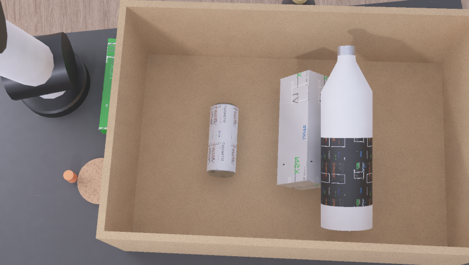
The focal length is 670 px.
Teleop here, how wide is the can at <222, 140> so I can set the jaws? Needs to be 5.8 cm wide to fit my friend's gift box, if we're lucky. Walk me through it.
Depth ~ 123.7 cm
Edges: (209, 139), (237, 140)
Size in pixels = sqrt((237 - 209)**2 + (140 - 139)**2) = 28 px
Real size = depth * size in pixels / focal length = 123.7 * 28 / 670 = 5.2 cm
